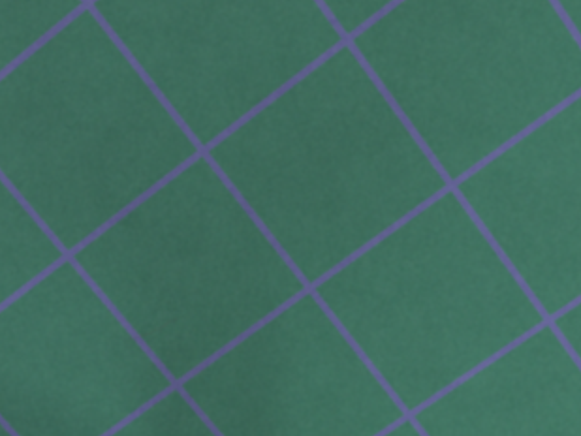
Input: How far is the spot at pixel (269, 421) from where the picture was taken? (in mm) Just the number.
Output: 165
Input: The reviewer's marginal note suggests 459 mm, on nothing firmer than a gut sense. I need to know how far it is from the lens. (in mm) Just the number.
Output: 165
